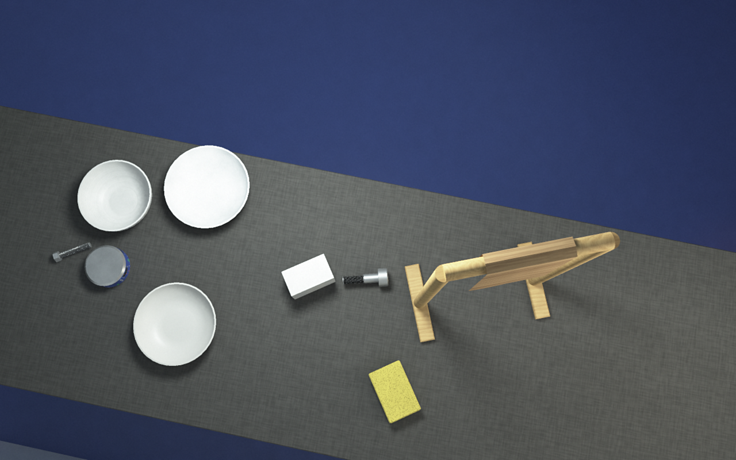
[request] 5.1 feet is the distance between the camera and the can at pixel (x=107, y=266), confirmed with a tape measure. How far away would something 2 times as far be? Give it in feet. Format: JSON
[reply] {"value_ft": 10.2}
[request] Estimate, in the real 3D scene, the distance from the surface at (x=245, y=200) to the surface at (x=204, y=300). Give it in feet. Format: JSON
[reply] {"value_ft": 0.8}
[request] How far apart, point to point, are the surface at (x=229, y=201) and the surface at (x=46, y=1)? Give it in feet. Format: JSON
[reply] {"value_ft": 5}
